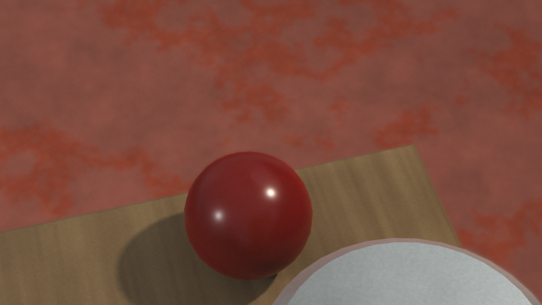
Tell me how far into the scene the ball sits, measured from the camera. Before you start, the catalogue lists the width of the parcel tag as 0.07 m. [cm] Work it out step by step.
Physical span ≈ 4.2 cm
Endpoints: (184, 219), (312, 211)
Apparent span = √((312 − 184)² + (219 − 211)²) = 128 px
Focal length ≈ 1160 px
Distance from the camera = focal length × physical span / apparent span = 1160 × 4.2 / 128 = 38.1 cm
